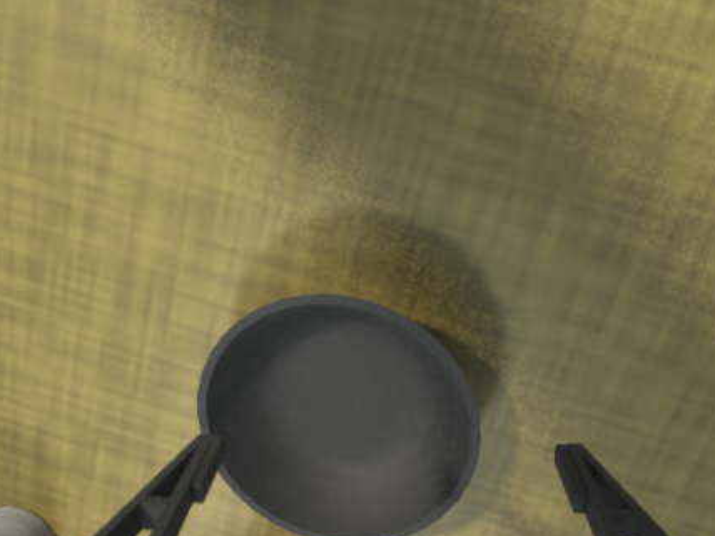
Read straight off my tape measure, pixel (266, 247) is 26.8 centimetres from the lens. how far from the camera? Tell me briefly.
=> Based on your figure, 26.8 centimetres.
